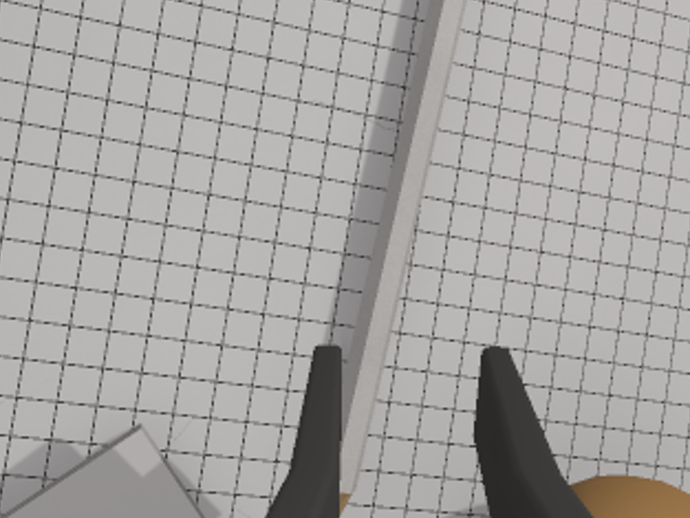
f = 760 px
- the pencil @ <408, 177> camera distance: 169 millimeters.
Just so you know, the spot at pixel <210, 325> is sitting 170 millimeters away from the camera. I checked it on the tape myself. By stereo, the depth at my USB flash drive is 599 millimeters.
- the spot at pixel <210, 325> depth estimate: 170 millimeters.
